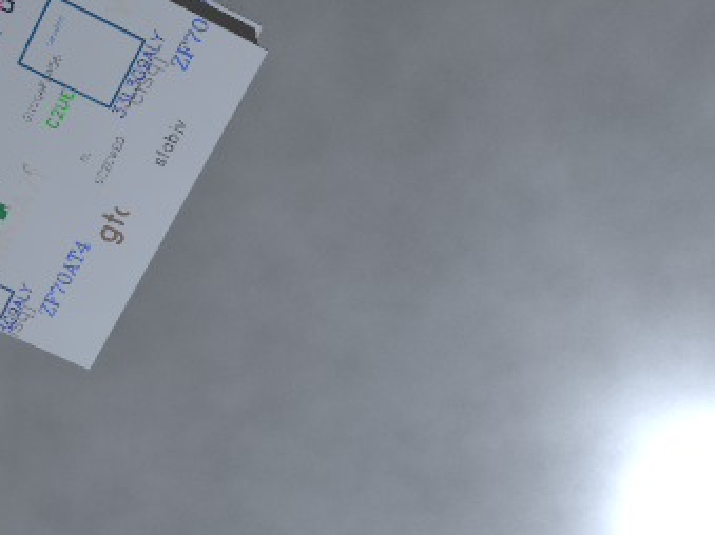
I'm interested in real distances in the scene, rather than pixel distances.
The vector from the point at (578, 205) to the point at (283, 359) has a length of 112 mm.
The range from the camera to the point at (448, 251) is 406 mm.
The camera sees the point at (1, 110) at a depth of 336 mm.
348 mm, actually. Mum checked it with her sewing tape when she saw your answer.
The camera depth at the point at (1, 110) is 348 mm.
